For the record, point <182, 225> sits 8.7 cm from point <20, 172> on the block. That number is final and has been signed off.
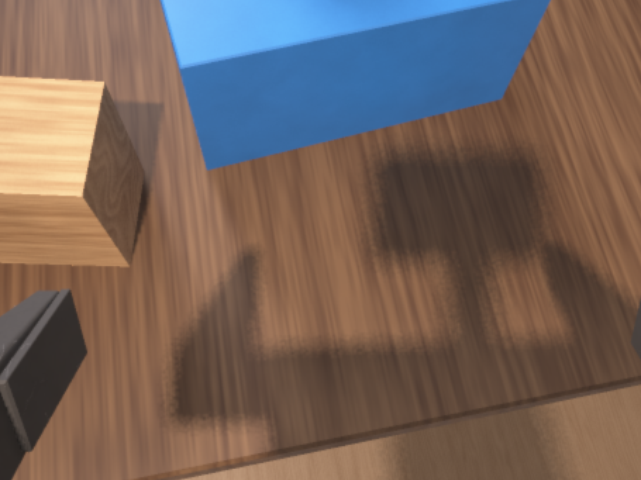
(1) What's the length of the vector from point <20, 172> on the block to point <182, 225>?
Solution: 8.7 cm
